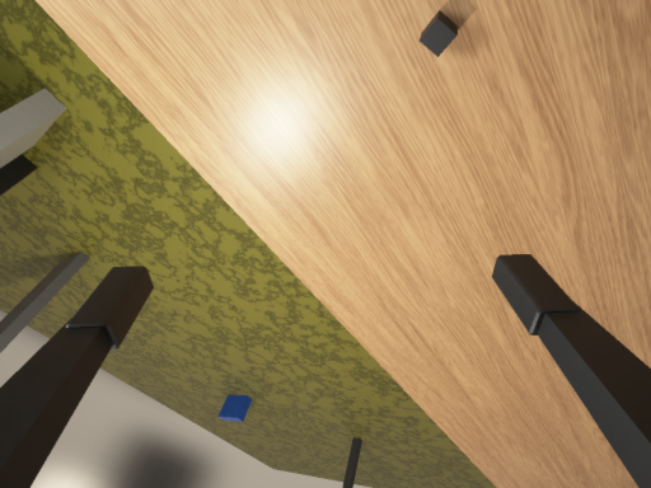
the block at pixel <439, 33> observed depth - 29.5 cm.
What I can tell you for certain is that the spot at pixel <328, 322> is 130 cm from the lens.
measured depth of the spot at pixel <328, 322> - 130 cm.
